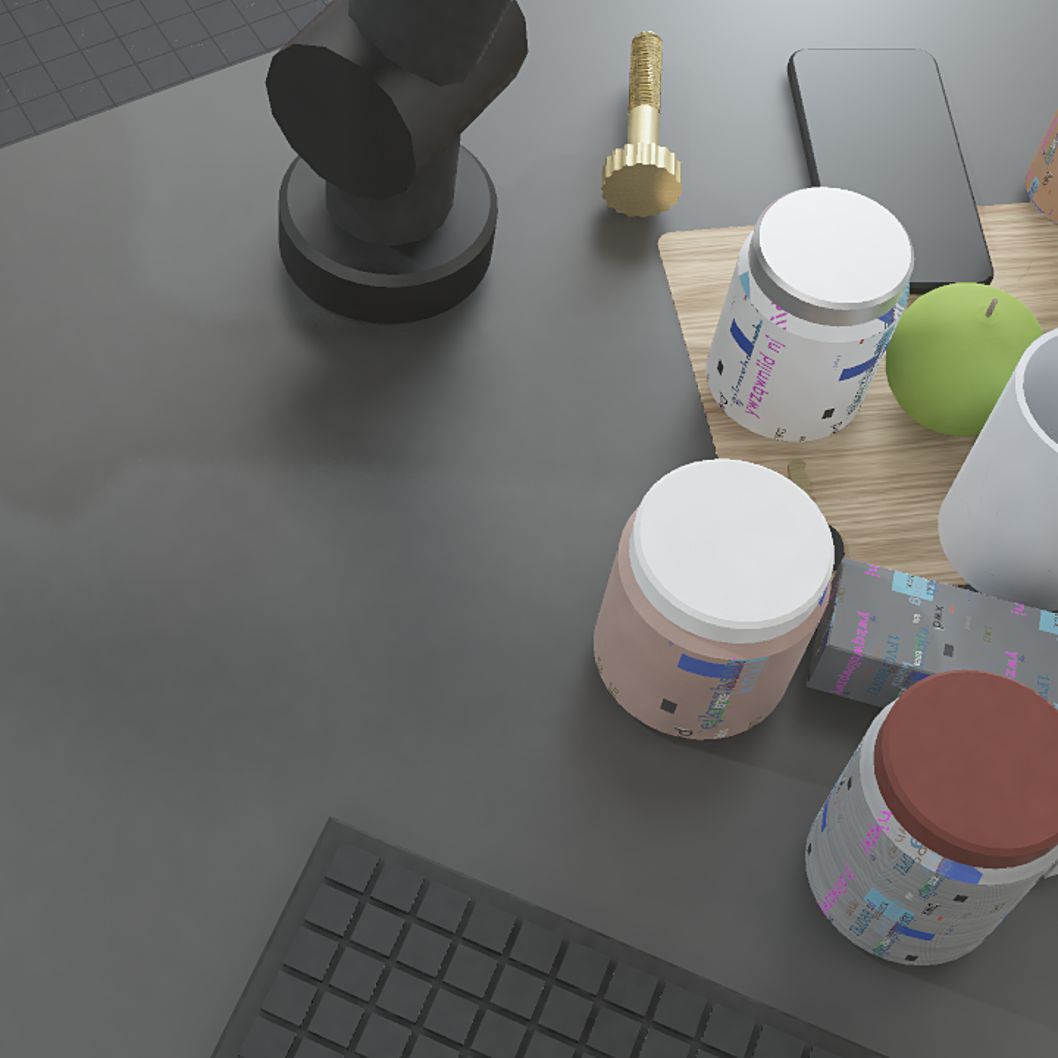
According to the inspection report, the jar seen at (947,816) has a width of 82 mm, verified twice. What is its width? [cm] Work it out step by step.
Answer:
True size = 8.2 cm (as stated)
Answer: 8.2 cm
